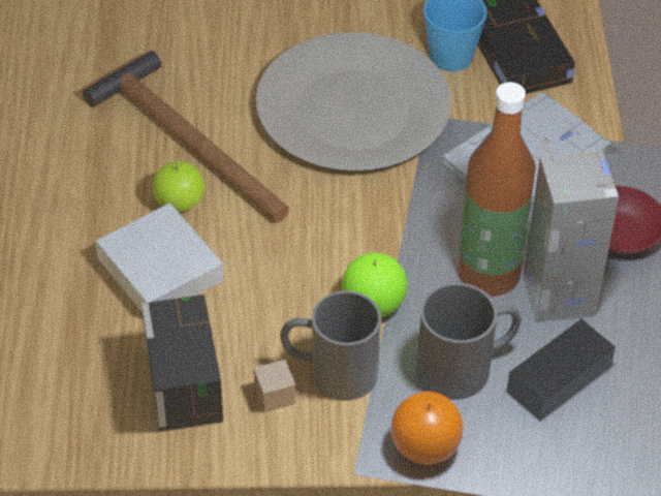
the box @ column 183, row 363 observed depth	1.98 m
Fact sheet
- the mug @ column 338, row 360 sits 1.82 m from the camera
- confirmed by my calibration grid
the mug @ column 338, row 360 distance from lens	1.82 m
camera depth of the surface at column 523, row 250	1.93 m
